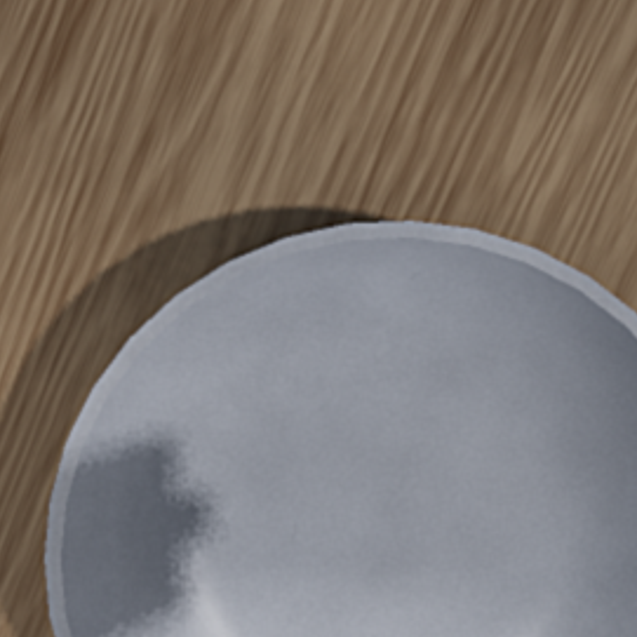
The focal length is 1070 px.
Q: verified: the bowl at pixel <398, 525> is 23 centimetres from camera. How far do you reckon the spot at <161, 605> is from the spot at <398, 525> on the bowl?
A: 5.2 centimetres
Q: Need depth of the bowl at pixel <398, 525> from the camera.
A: 23 centimetres
